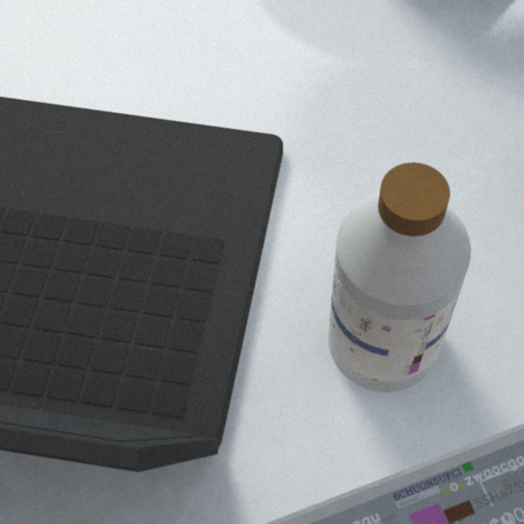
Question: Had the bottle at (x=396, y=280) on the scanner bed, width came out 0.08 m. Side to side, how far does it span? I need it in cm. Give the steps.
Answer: Real size = 8.0 cm (your figure)
Answer: 8.0 cm
